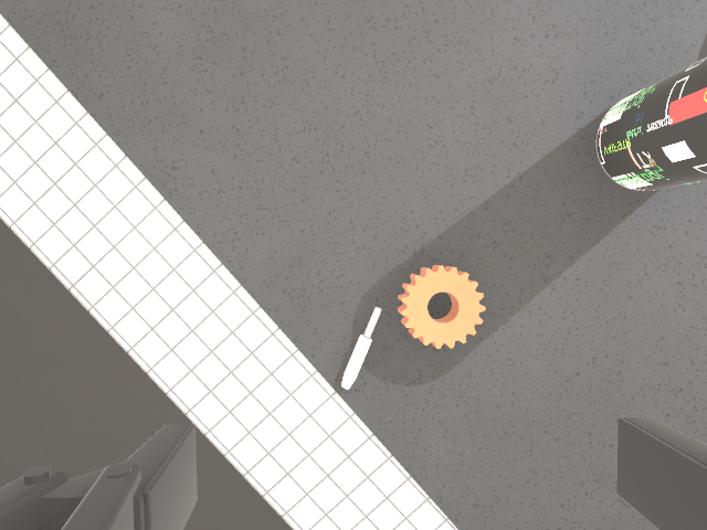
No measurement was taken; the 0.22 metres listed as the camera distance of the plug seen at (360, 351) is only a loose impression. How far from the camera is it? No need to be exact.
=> 0.26 metres.
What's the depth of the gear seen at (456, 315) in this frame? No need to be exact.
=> 0.26 metres.
